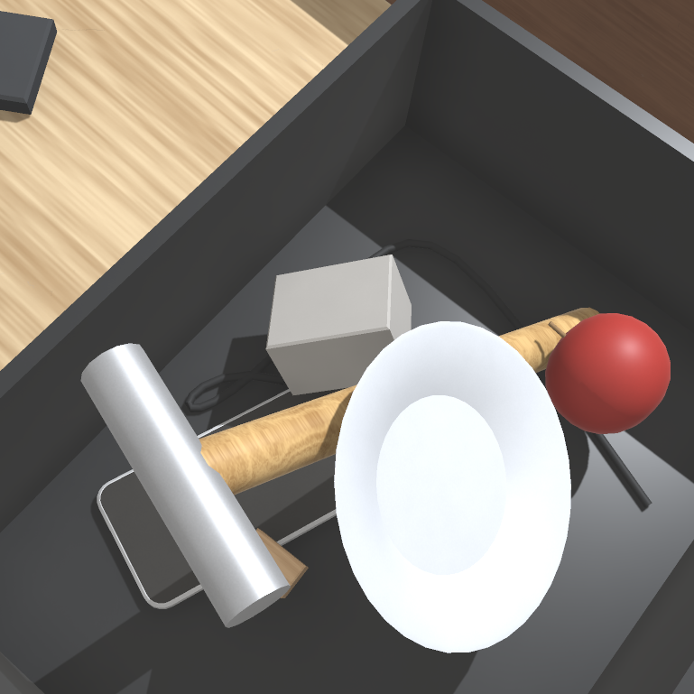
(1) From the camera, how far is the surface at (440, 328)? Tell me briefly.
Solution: About 41.2 centimeters.
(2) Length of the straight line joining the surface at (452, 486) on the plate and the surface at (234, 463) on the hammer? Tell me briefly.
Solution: Somewhere around 11.5 centimeters.
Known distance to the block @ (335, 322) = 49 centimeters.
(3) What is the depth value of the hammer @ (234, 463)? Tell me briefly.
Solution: The camera is 36.6 centimeters from the hammer @ (234, 463).
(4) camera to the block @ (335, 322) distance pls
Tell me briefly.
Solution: It's 49 centimeters.
